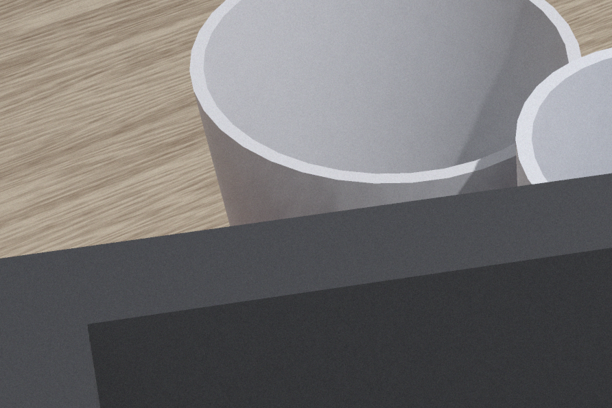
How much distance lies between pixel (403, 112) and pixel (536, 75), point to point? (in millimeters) 45 mm
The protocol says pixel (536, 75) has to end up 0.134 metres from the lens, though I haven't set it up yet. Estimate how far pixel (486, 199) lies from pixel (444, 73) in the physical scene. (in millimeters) 203 mm
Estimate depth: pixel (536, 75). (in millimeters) 377 mm
